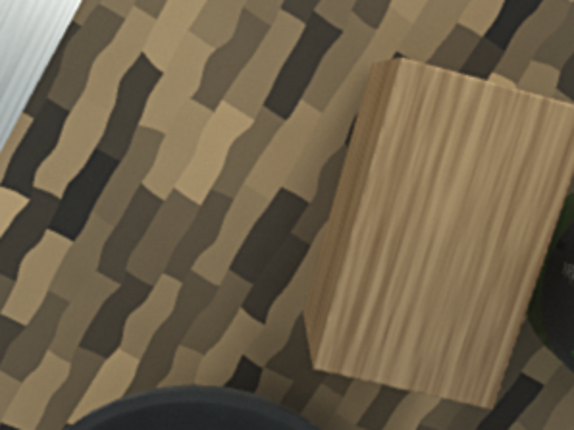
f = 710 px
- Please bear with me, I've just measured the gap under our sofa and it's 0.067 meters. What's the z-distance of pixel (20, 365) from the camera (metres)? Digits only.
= 0.207
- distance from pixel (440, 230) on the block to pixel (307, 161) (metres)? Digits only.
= 0.052
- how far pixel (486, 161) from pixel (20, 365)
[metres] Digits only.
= 0.143
